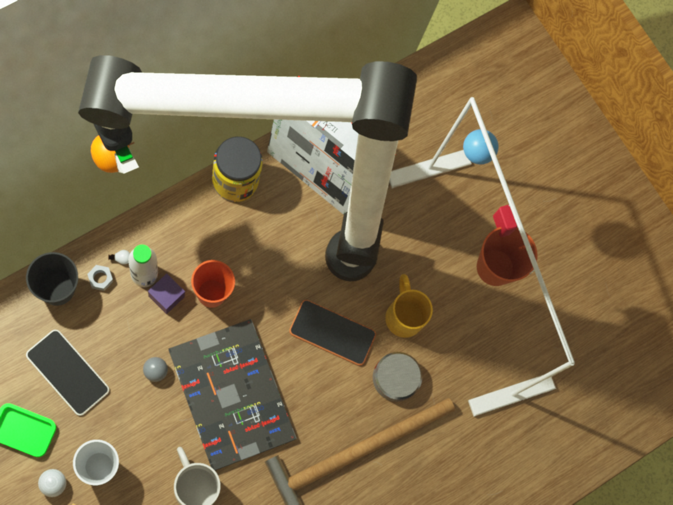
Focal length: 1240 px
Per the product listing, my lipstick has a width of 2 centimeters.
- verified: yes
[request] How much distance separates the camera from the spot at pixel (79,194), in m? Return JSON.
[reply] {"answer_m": 2.63}
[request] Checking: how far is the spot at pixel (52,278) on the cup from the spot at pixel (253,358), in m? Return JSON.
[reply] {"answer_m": 0.38}
